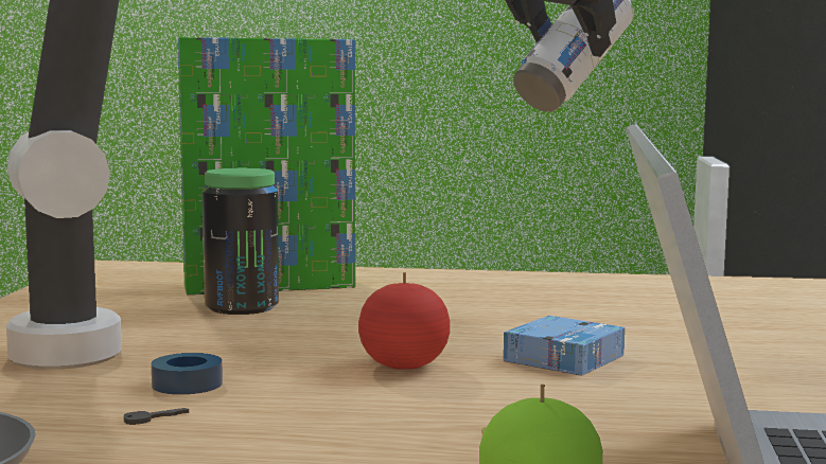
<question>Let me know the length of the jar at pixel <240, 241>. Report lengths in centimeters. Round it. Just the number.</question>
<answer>15</answer>
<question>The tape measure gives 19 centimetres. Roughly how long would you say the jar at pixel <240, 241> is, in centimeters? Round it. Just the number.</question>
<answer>19</answer>
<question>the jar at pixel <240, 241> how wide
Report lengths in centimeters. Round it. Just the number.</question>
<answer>10</answer>
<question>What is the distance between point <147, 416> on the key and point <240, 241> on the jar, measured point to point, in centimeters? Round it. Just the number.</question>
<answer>45</answer>
